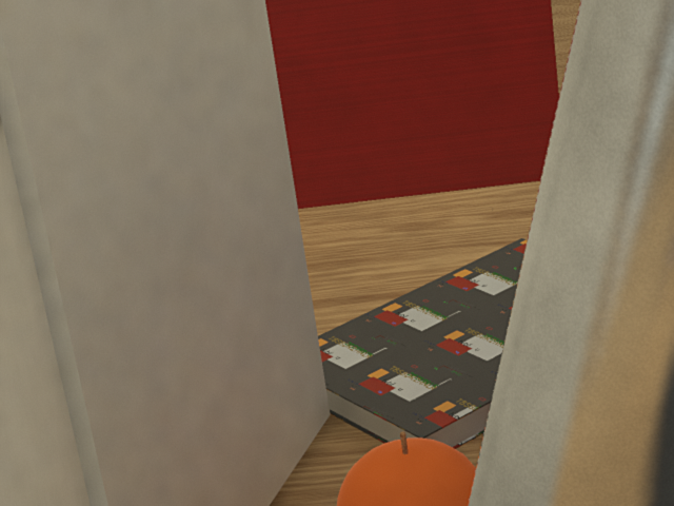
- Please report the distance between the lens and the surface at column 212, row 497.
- 78.7 cm
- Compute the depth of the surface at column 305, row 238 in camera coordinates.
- 113.6 cm
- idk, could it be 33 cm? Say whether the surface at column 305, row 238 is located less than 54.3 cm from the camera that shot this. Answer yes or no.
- No
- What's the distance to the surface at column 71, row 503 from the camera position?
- 64.7 cm
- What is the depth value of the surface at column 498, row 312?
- 97.1 cm
